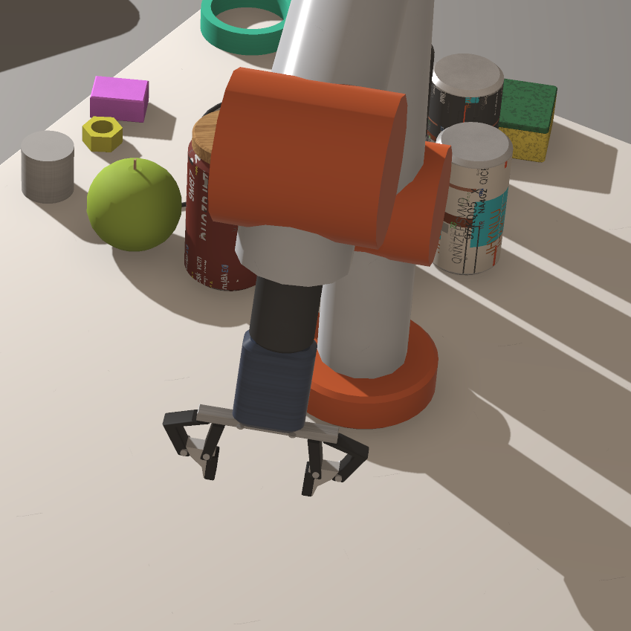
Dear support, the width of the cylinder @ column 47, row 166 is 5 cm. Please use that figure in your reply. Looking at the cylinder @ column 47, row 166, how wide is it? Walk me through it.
Actual span = 5.0 cm (from the question)
There's nothing to calculate: the width is 5.0 cm.
